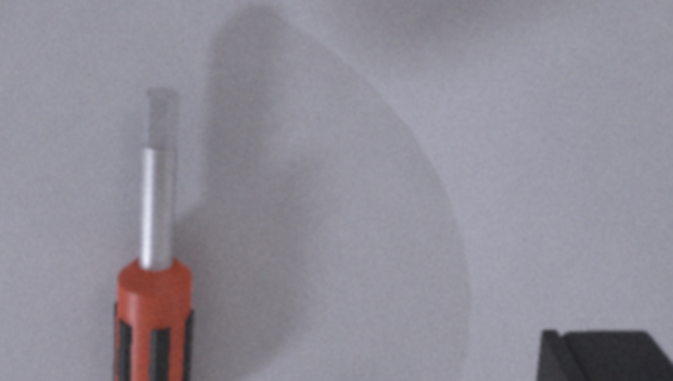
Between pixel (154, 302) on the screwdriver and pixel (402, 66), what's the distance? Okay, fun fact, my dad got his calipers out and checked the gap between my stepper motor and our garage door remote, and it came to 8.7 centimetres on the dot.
~6.3 centimetres

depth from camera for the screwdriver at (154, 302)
~12.3 centimetres

